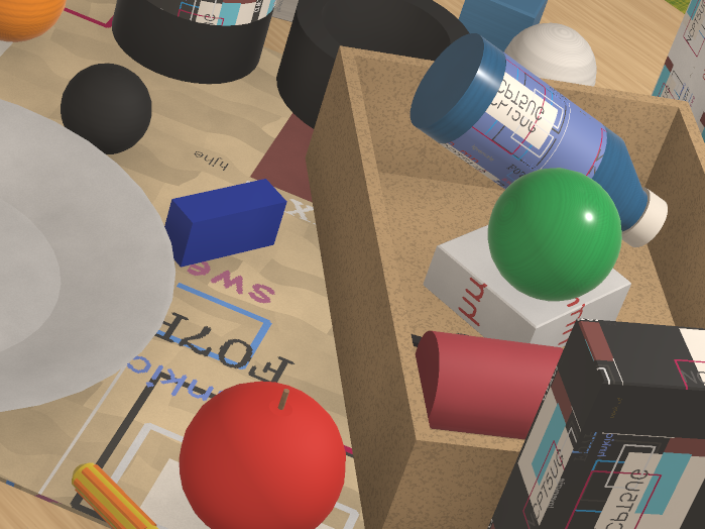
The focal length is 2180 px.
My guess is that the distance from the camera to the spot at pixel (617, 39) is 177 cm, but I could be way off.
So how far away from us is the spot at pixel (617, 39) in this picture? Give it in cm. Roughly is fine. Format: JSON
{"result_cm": 140}

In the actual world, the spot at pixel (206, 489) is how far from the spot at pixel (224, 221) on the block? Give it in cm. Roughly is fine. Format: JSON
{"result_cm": 21}

